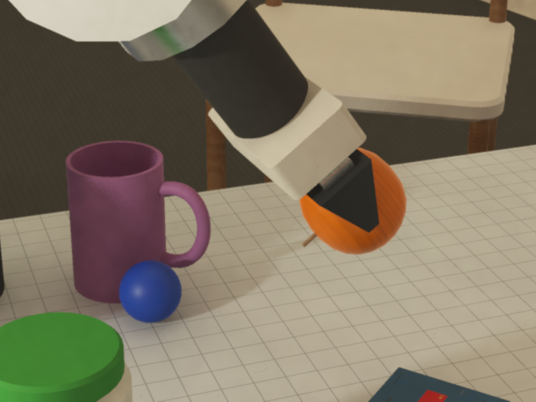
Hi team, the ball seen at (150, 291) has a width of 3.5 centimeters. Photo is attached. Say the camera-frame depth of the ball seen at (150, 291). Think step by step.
Physical size = 3.5 cm (from the question)
Edge pixels: (119, 291), (180, 291)
Size in pixels = 180 - 119 = 61 px
Focal length ≈ 1210 px
Depth = focal length × physical size / size in pixels = 1210 × 3.5 / 61 = 69.4 cm
